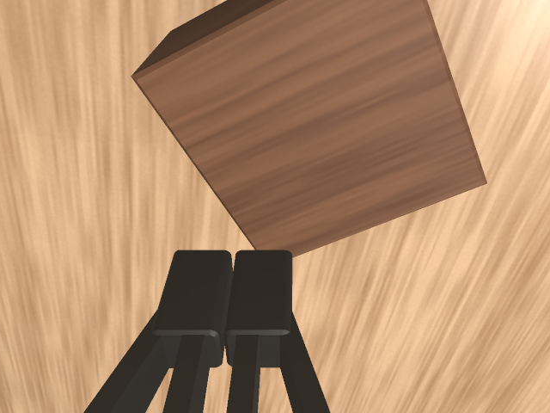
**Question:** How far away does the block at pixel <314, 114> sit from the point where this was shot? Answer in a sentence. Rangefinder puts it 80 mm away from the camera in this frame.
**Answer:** The distance from the camera to the block at pixel <314, 114> is 80 mm.

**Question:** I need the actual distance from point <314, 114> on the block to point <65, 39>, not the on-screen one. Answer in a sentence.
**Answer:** The direct distance between point <314, 114> on the block and point <65, 39> works out to 60 mm.

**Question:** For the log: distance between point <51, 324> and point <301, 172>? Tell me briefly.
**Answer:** Straight-line distance, point <51, 324> to point <301, 172>: 110 mm.

